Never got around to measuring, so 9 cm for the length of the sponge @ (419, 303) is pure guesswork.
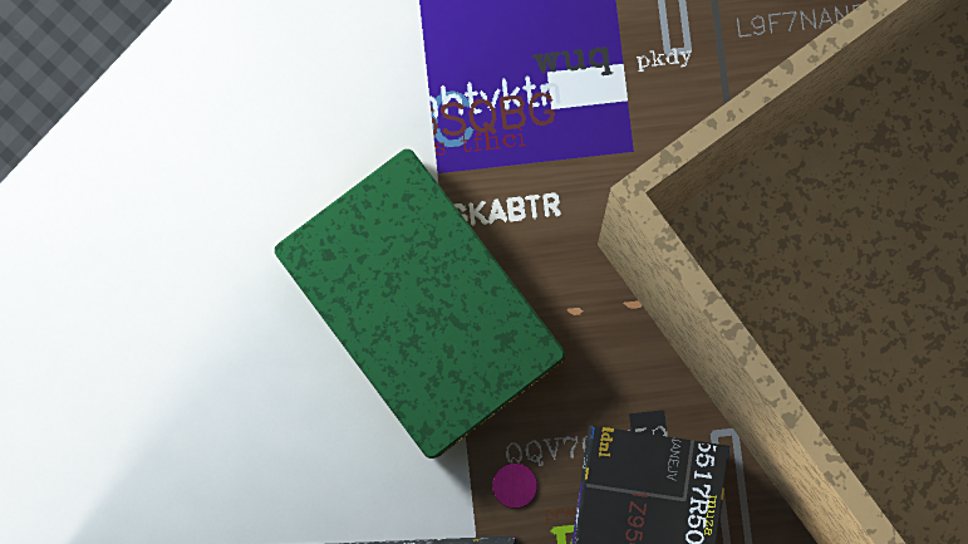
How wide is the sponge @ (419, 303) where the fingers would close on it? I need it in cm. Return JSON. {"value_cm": 7.2}
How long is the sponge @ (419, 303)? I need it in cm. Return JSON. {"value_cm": 11}
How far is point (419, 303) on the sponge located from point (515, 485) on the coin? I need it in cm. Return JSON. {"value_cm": 9}
